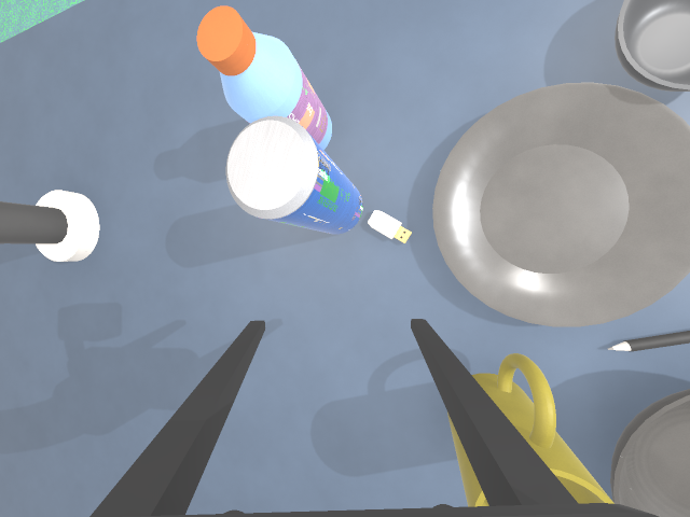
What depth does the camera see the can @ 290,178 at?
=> Its depth is about 132 mm.
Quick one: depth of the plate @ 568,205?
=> That's 214 mm.
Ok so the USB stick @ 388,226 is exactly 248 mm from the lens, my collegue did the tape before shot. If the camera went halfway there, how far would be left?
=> Going by the figure you gave, it's 124 mm.
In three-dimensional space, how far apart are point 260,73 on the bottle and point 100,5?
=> I get 365 mm.
